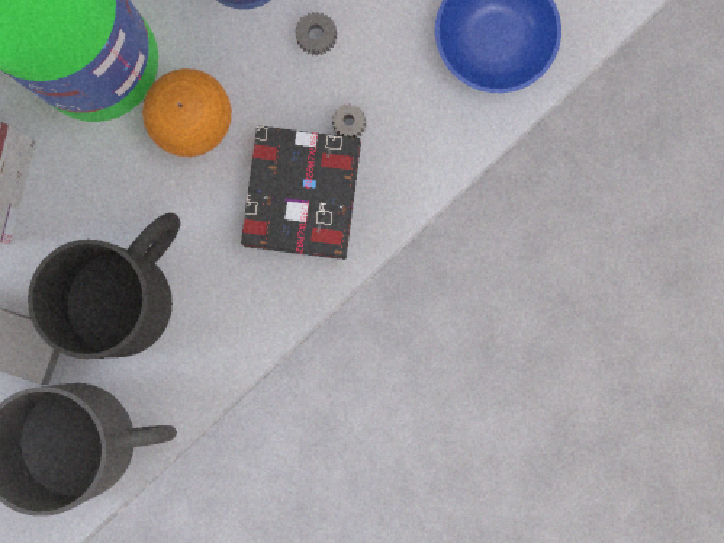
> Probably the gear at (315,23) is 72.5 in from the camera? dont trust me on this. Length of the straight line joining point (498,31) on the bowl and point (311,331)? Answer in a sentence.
The Euclidean distance from point (498,31) on the bowl to point (311,331) measures 9.6 in.
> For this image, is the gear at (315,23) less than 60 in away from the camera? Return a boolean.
True
